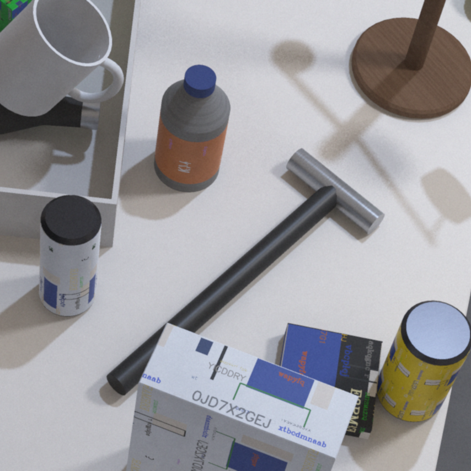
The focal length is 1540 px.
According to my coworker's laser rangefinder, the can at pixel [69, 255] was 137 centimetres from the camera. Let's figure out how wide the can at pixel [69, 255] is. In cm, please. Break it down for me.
Distance from the camera ≈ 137.0 cm (from the question)
Edge pixels: (39, 255), (98, 256)
Span in pixels = √((98 - 39)² + (256 - 255)²) = 59 px
Physical span = distance from the camera · span in pixels / focal length = 137.0 · 59 / 1540 = 5.2 cm
